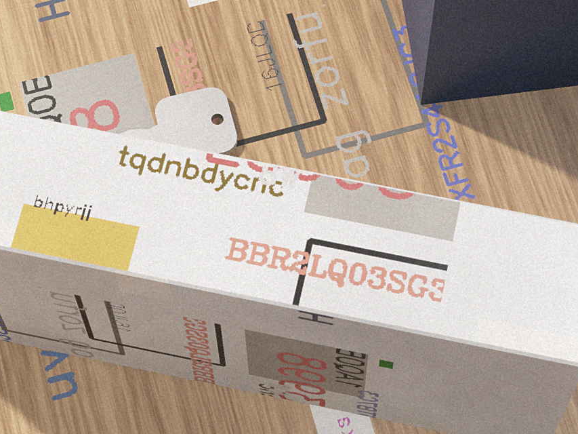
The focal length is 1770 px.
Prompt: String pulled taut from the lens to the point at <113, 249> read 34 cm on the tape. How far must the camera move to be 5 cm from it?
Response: 29 cm

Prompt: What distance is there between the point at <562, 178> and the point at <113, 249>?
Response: about 12.2 cm

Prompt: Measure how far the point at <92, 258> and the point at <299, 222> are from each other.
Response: about 4.1 cm

